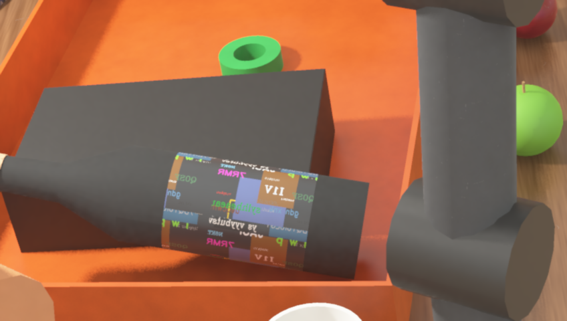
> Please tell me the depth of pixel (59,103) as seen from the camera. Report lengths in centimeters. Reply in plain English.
The camera sees pixel (59,103) at a depth of 128.9 cm.
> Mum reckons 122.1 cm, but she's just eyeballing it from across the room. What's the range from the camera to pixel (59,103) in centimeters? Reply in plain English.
Along the camera's viewing axis, pixel (59,103) is 128.9 cm out.
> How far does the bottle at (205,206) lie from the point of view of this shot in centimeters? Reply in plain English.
The bottle at (205,206) sits 109.5 cm from the camera.
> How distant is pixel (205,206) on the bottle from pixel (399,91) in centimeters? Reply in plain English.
As the crow flies, pixel (205,206) on the bottle to pixel (399,91) is 31.8 cm.
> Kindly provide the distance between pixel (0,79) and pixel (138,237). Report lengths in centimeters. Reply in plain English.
The distance from pixel (0,79) to pixel (138,237) is 30.1 cm.
